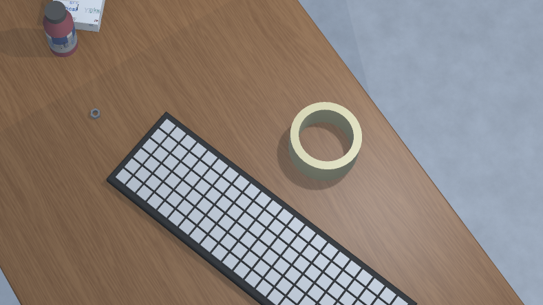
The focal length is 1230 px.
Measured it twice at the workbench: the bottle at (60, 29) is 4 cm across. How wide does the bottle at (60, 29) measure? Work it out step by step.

Physical size ≈ 4.0 cm (given)
No estimate is needed, so the answer is 4.0 cm.
